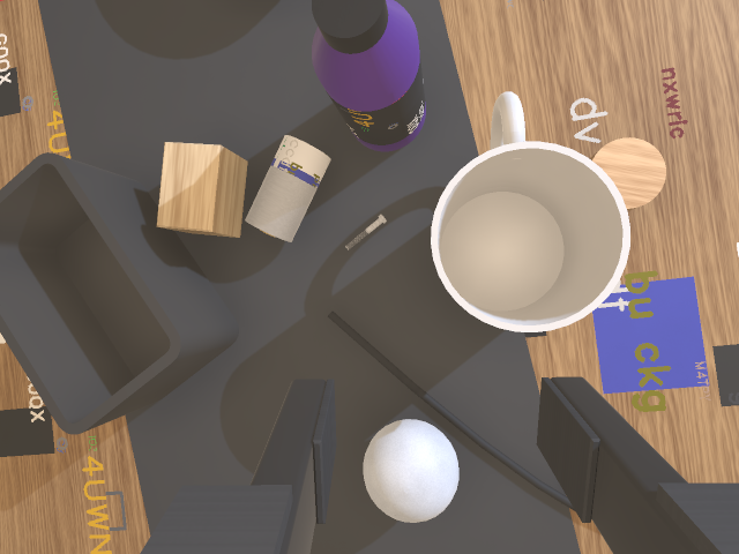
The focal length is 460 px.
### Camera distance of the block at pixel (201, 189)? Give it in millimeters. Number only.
283

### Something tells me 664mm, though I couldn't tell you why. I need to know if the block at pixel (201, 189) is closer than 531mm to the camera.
Yes

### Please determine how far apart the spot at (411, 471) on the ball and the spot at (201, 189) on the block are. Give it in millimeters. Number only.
206

